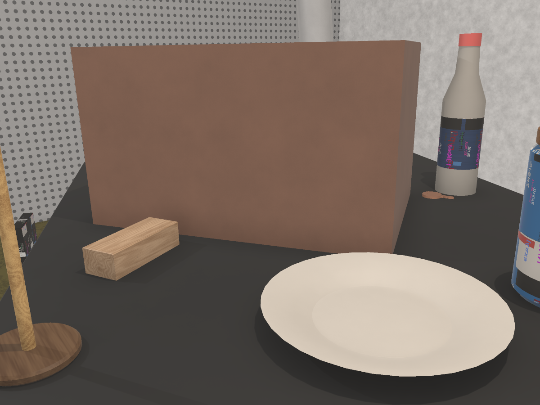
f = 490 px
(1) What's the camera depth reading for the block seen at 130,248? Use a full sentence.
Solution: The z-distance from the camera to the block seen at 130,248 is 49.1 centimeters.
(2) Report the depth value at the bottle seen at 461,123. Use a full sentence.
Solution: Seen from the camera, the bottle seen at 461,123 lies at a depth of 70.5 centimeters.
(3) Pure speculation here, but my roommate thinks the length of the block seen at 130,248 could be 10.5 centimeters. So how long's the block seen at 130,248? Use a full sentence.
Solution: The span of the block seen at 130,248 along its longest direction is 10.9 centimeters.
